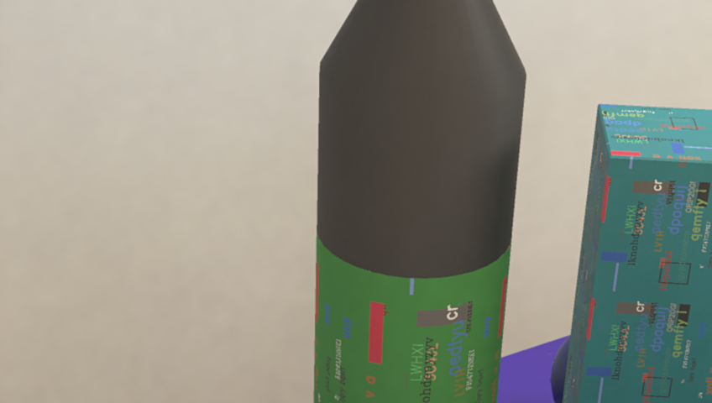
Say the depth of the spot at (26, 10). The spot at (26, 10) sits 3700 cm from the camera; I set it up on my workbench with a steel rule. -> That 3700 cm doesn't fit this picture. I'd estimate 81.7 cm.
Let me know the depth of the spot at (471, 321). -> 59.3 cm
